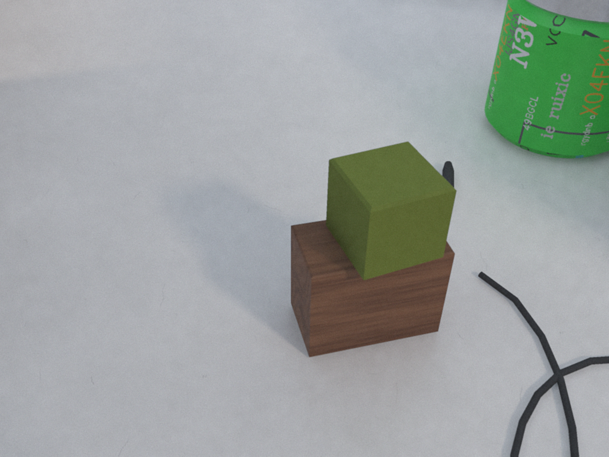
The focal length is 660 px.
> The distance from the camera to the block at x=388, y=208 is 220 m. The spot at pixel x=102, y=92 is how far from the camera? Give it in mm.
about 439 millimetres
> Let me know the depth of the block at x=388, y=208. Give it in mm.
220 m can't be right. It looks like about 219 millimetres.
